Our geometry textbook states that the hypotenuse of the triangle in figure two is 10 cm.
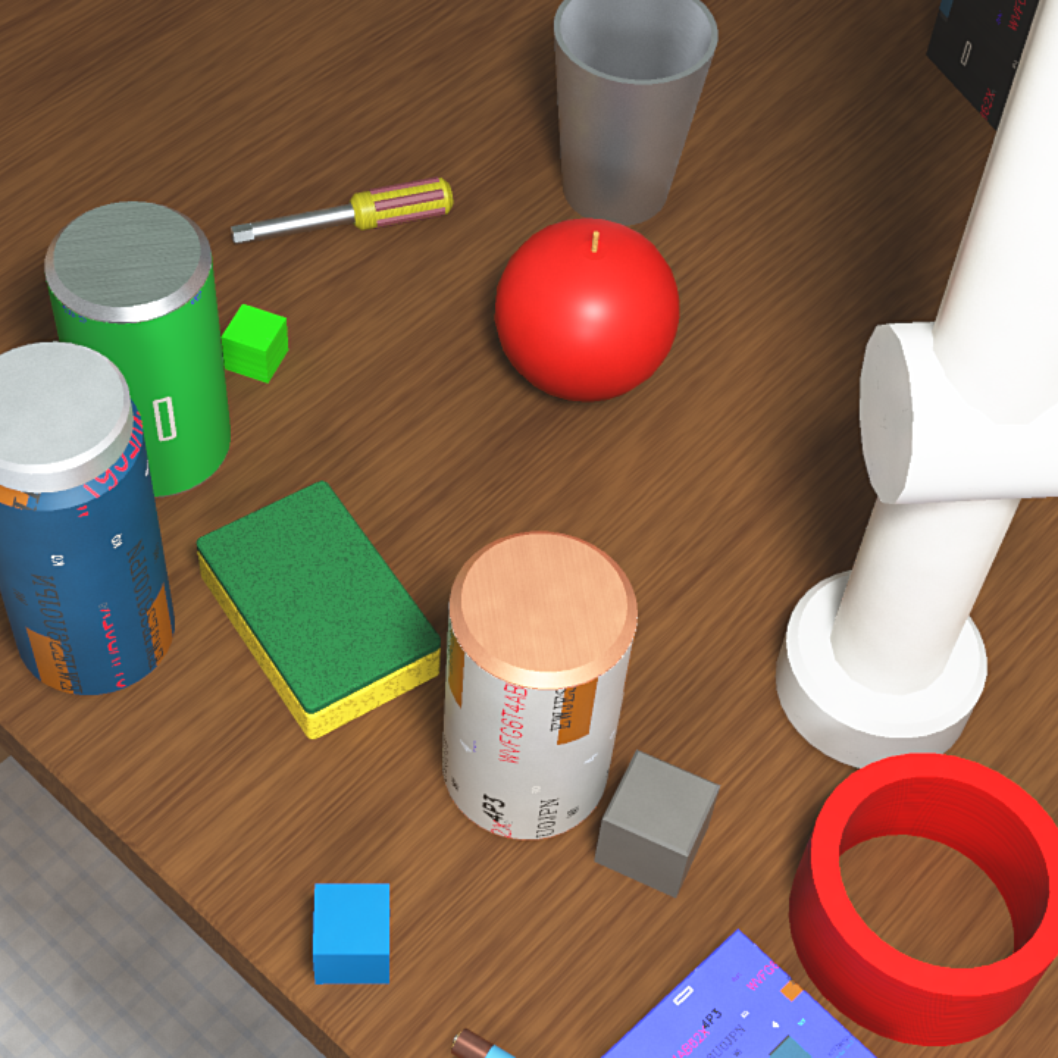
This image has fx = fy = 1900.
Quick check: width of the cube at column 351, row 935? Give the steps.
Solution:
Distance from the camera ≈ 68.7 cm
Opposite edges: (313, 934), (388, 934)
Apparent size = 388 − 313 = 75 px
Real size = distance from the camera × apparent size ÷ focal length = 68.7 × 75 ÷ 1900 = 2.7 cm
